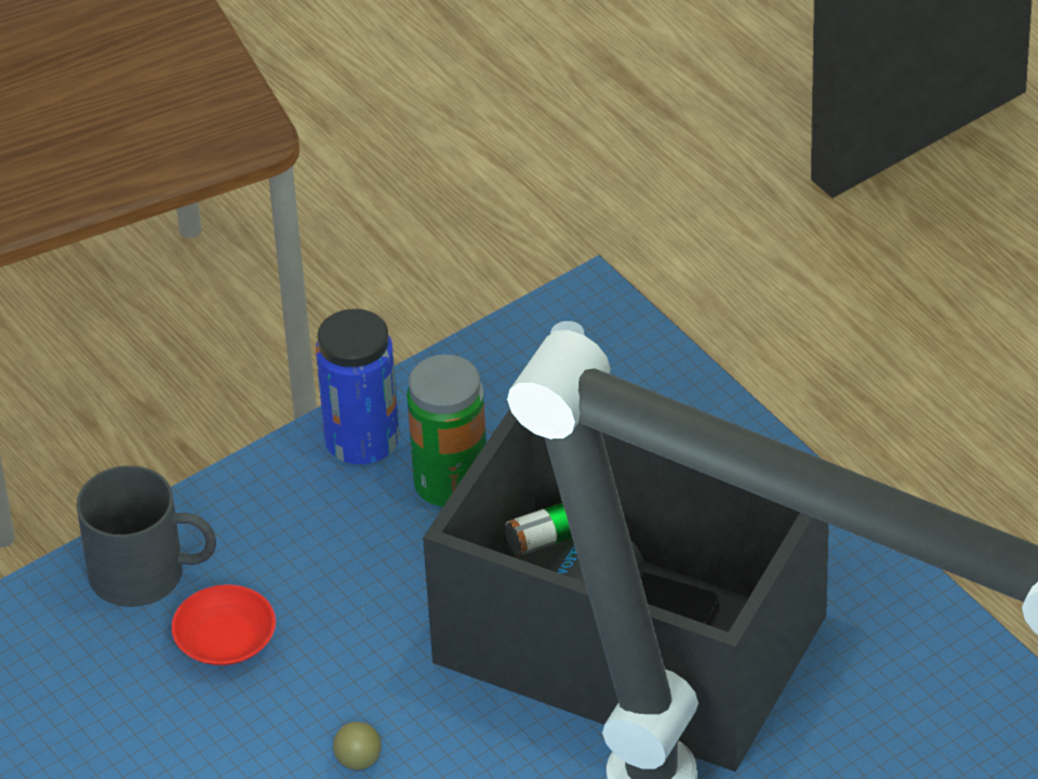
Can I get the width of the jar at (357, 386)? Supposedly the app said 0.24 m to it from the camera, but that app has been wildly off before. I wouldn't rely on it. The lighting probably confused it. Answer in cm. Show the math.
Depth ≈ 403.7 cm
Opposite edges: (319, 390), (394, 382)
Span in the image = √((394 - 319)² + (390 - 382)²) = 75 px
Focal length ≈ 4350 px
Actual span = depth · span in the image / focal length = 403.7 · 75 / 4350 = 7.0 cm
